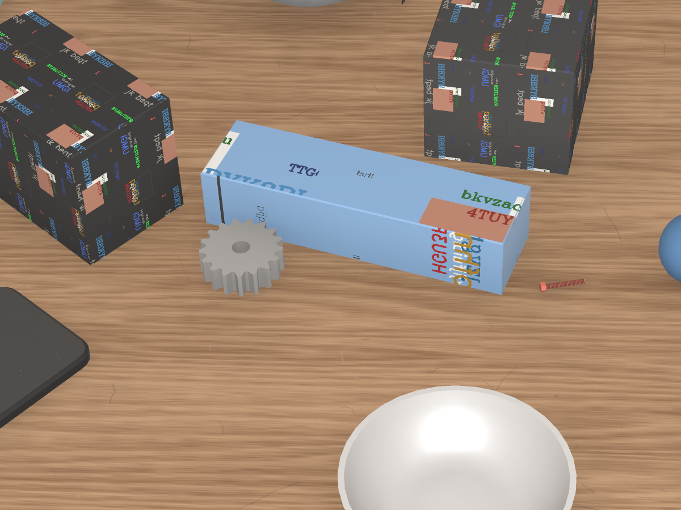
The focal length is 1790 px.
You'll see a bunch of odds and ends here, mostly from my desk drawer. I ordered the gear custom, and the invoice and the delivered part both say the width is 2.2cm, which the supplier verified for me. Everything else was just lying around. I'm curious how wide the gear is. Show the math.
Real span ≈ 2.2 cm (from the question)
So the width is 2.2 cm.
